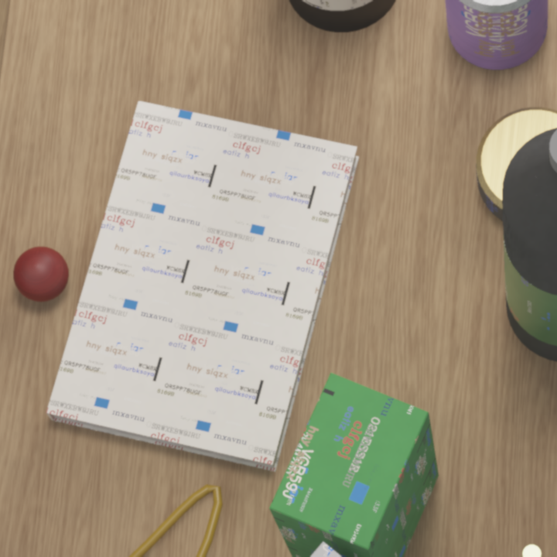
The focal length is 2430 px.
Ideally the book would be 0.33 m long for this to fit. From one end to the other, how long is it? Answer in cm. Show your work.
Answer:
Distance from the camera ≈ 173.2 cm
Opposite edges: (160, 444), (245, 124)
Apparent span = √((245 - 160)² + (444 - 124)²) = 331 px
Actual span = distance from the camera × apparent span / focal length = 173.2 × 331 / 2430 = 23.6 cm
